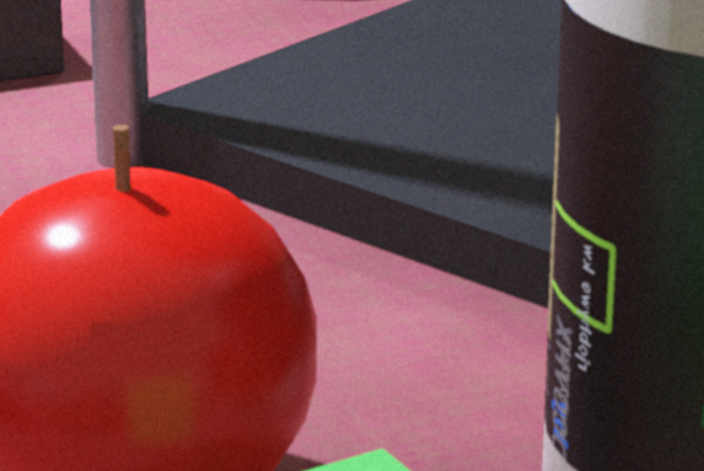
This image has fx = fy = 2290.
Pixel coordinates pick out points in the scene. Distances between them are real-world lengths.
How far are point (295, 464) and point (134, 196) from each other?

about 2.5 inches

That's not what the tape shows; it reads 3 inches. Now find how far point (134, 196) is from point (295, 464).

3 inches

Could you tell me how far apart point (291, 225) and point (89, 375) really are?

about 7.1 inches

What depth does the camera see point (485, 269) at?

about 21.6 inches

